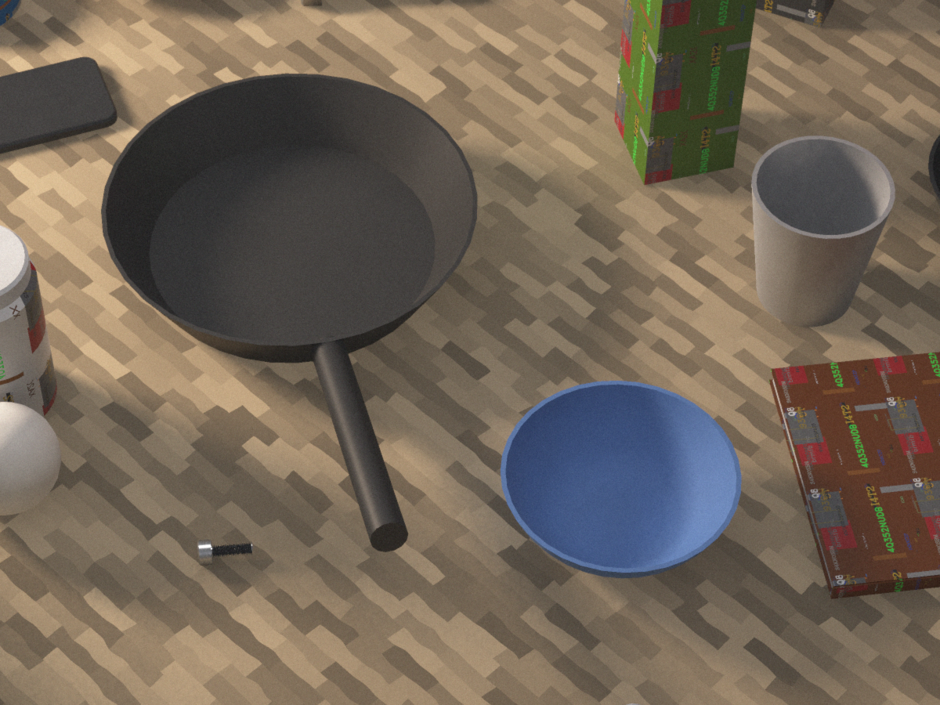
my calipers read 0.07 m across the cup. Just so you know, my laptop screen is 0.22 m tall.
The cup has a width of 0.07 m.
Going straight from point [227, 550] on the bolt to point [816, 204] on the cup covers 0.38 m.
